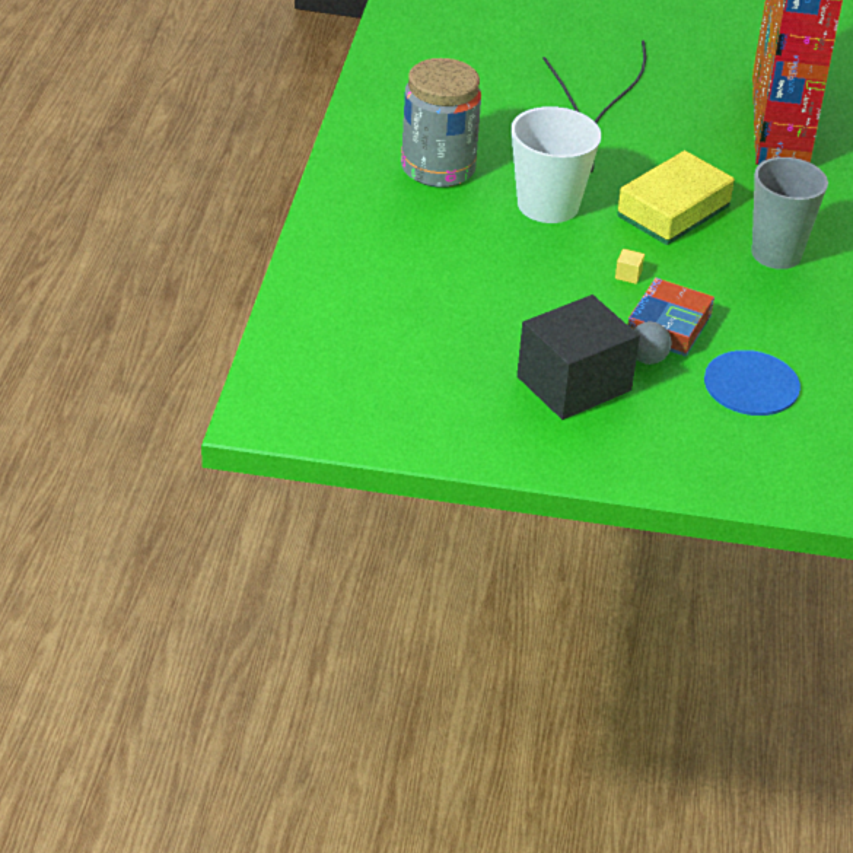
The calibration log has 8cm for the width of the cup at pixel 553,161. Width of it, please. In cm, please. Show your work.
Physical size = 8.0 cm (given)
Answer: 8.0 cm
